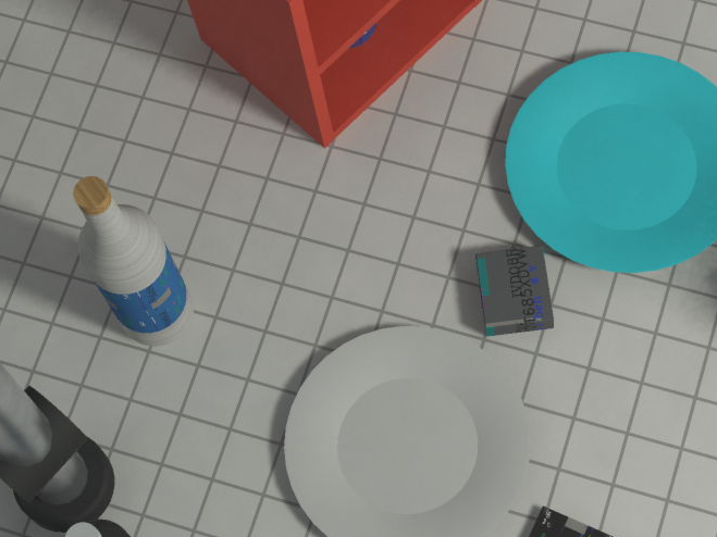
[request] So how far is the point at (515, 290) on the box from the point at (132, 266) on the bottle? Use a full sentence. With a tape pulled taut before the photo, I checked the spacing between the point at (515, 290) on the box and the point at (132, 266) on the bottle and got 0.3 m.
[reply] Taking depth into account, the point at (515, 290) on the box and the point at (132, 266) on the bottle are 0.3 m apart.
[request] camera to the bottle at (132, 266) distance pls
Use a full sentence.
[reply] The bottle at (132, 266) sits 1.27 m from the camera.
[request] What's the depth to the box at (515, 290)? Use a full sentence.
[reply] Relative to the camera, the box at (515, 290) sits at a depth of 1.38 m.
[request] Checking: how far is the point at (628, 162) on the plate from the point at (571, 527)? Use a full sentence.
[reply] Taking depth into account, the point at (628, 162) on the plate and the point at (571, 527) are 0.3 m apart.
